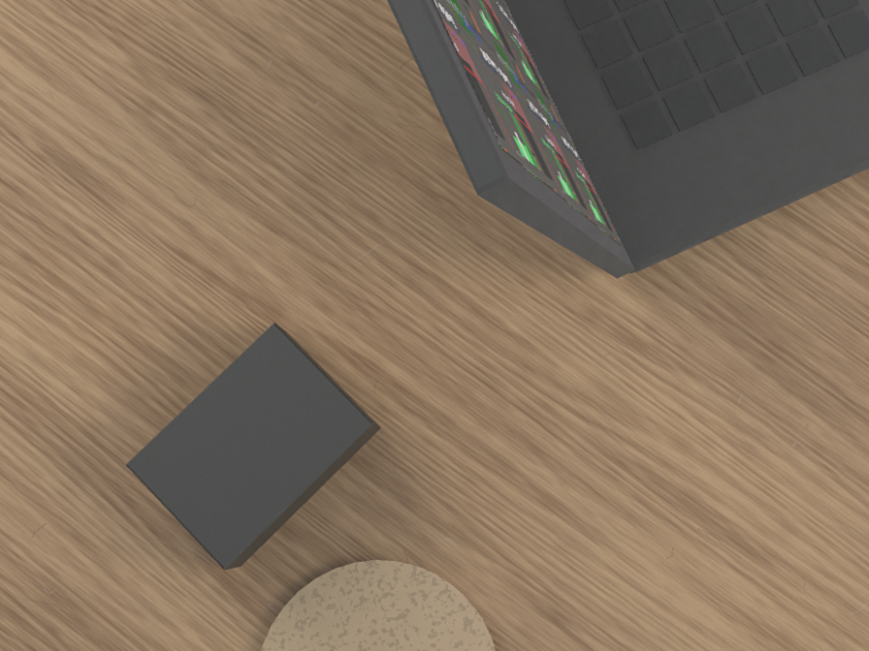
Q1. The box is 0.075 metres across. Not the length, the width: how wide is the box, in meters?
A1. 0.075 metres.

